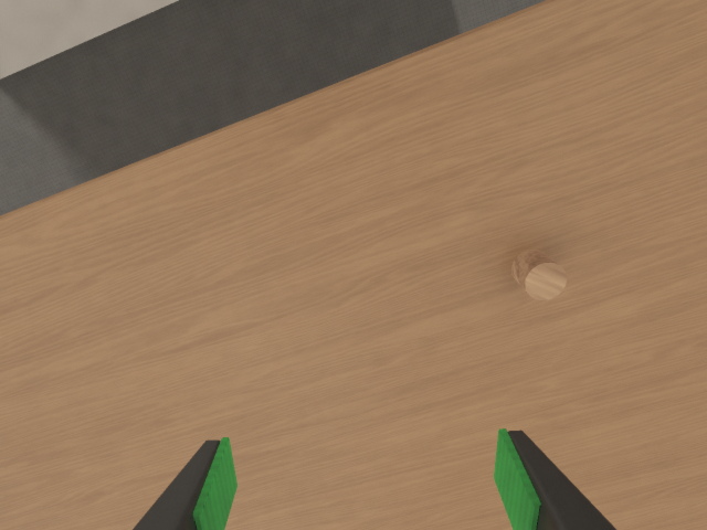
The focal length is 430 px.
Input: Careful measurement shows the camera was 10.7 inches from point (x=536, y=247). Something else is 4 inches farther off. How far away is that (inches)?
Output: 14.7 inches
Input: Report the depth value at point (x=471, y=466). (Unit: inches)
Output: 13.2 inches
